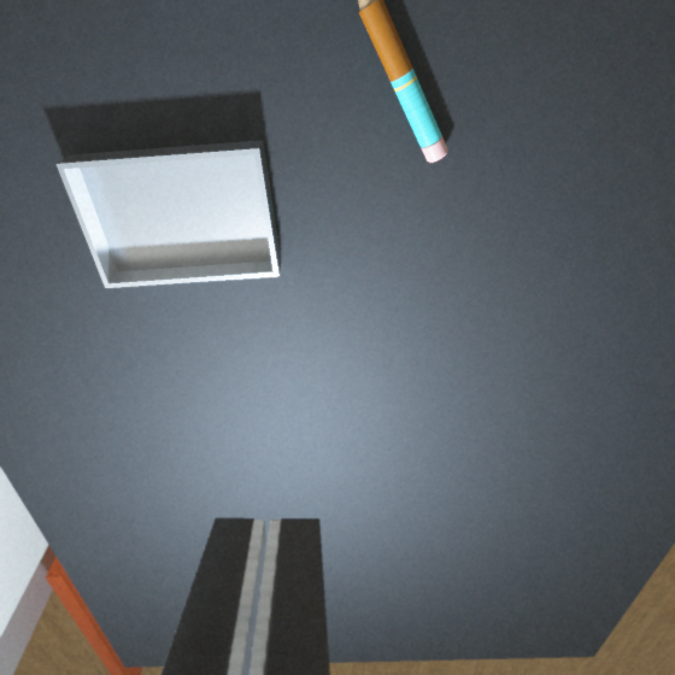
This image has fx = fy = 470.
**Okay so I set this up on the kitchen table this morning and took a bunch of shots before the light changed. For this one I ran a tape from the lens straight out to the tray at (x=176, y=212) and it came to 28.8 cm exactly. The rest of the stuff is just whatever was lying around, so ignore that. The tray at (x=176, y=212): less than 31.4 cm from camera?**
yes

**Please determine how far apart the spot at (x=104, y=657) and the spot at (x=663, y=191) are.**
about 135.1 cm

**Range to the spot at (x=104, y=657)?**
about 107.9 cm

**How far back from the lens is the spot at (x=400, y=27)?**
about 23.8 cm

